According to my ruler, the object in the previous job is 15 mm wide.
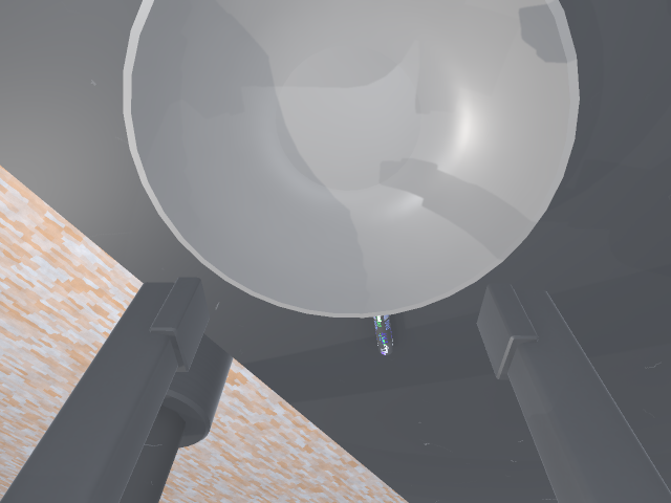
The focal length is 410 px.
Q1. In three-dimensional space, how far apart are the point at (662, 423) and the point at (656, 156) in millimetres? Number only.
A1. 248

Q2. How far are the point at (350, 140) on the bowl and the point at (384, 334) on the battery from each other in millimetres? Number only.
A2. 132

